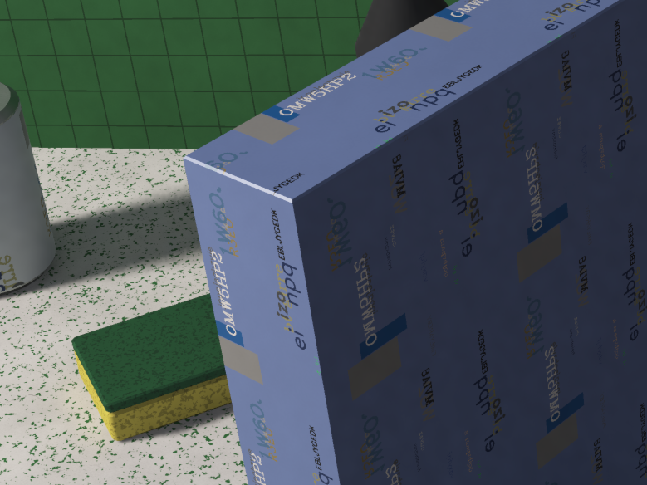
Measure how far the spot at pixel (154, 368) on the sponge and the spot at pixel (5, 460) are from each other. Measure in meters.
0.089 metres.
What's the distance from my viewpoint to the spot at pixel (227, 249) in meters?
0.683 metres.
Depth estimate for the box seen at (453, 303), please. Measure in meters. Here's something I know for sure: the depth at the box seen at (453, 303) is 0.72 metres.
0.72 metres.
